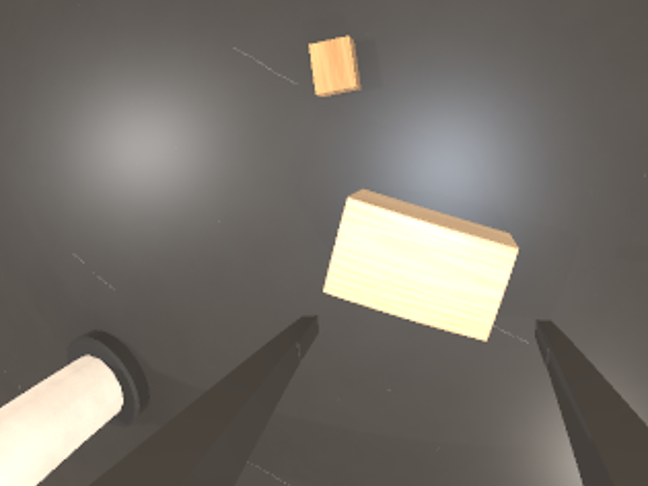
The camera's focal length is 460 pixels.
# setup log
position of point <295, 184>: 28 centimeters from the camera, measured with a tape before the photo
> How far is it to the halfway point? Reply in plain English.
It works out to 14 centimeters.
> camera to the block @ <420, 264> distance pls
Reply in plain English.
The camera is 22.7 centimeters from the block @ <420, 264>.
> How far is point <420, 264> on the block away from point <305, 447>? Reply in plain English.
18.2 centimeters
